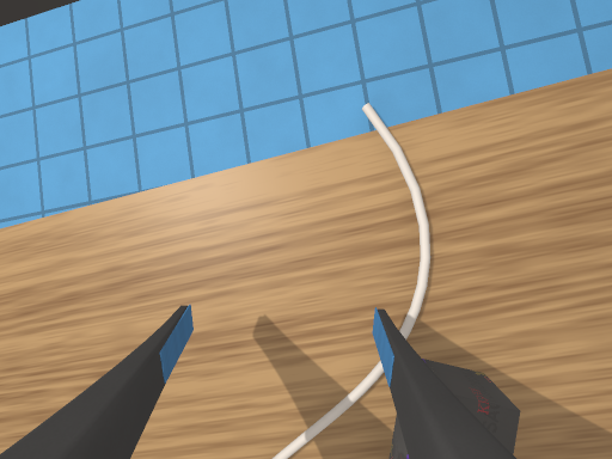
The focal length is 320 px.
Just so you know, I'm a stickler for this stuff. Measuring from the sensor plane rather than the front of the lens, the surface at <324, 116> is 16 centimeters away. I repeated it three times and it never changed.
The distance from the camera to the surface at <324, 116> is 16 centimeters.
